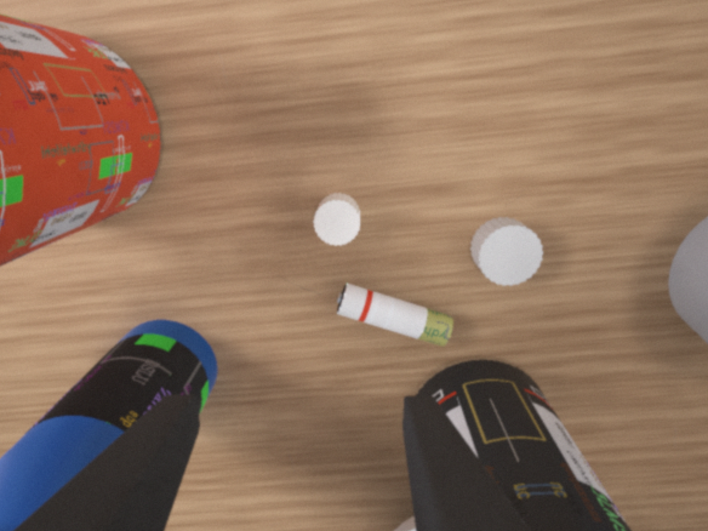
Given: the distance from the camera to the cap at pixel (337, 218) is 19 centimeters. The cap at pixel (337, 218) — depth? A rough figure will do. 19 centimeters
